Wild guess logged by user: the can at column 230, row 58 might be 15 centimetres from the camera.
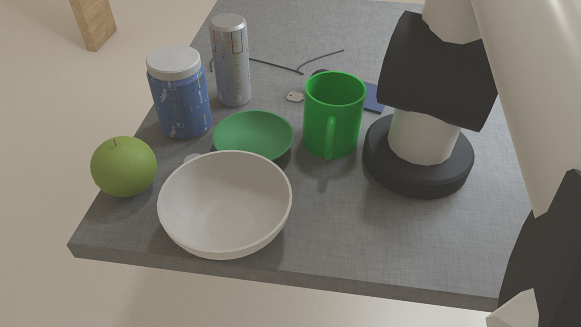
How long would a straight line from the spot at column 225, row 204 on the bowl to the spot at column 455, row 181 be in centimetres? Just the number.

28.5

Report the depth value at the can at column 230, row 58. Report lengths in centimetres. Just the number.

58.6

